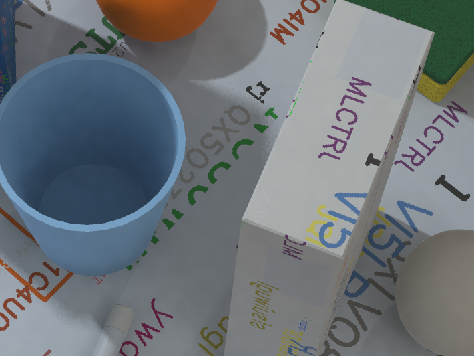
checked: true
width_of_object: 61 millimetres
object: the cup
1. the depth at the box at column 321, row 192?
455 millimetres
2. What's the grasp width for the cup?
61 millimetres
